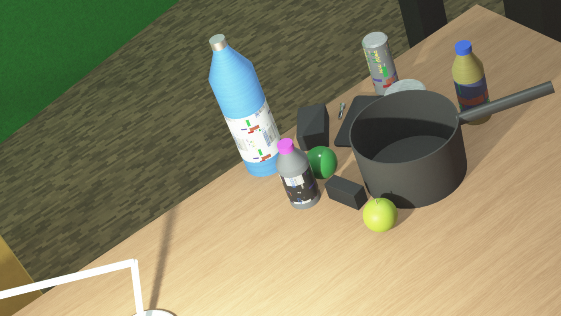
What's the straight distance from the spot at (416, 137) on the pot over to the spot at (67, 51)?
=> 2.6 metres
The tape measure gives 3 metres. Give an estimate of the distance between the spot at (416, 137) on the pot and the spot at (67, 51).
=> 3 metres
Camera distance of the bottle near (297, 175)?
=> 1.9 metres
